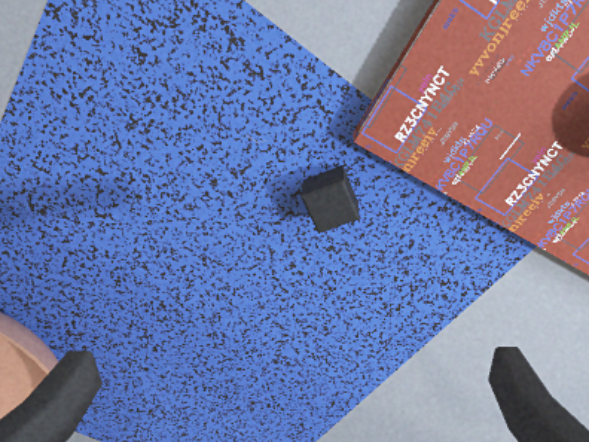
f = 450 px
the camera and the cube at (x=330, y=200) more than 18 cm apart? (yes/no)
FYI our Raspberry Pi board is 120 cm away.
Yes.
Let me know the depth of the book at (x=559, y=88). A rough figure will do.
Maybe 20 cm.
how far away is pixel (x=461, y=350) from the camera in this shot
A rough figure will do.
The camera is 30 cm from pixel (x=461, y=350).
